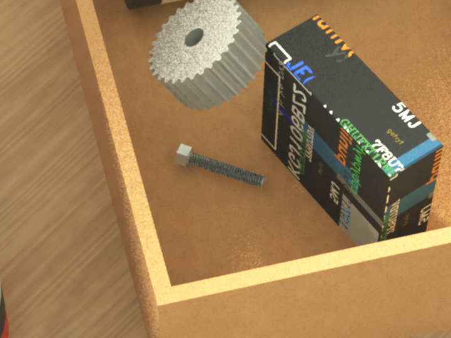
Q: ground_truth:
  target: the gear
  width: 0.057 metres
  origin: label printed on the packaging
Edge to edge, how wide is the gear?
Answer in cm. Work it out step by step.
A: Real span ≈ 5.7 cm (given)
There's nothing to calculate: the width is 5.7 cm.
